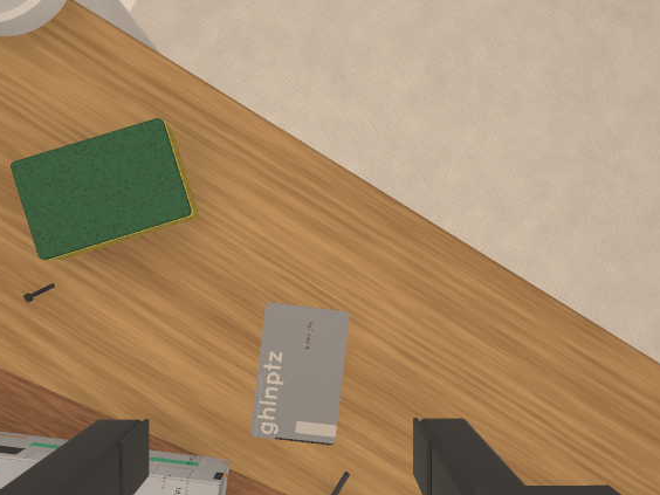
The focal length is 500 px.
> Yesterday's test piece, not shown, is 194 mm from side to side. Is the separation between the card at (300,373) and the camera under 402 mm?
yes
